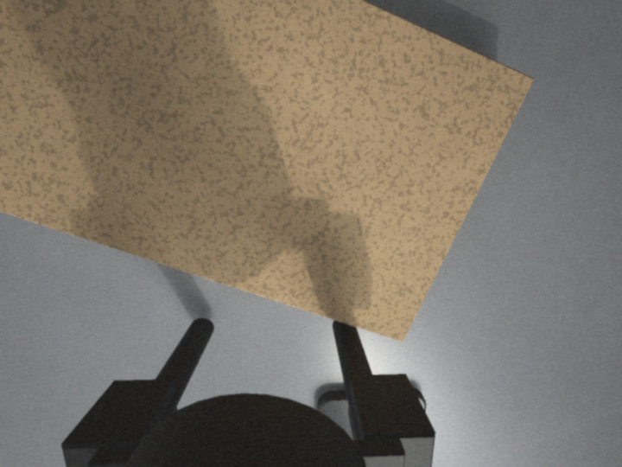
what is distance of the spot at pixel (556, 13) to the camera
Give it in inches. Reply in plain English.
That's 6 inches.
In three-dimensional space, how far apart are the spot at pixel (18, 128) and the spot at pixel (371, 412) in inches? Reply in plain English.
Around 7 inches.
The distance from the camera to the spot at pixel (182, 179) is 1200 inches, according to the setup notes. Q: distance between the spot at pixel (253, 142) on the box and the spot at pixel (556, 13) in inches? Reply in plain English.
6 inches
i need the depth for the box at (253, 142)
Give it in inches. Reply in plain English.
Approximately 5 inches.
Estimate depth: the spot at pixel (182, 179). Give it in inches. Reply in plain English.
It looks closer to 6 inches, so I'd double-check that 1200 inches.
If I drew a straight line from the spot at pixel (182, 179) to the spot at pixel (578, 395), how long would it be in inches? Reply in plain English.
That's roughly 11 inches.
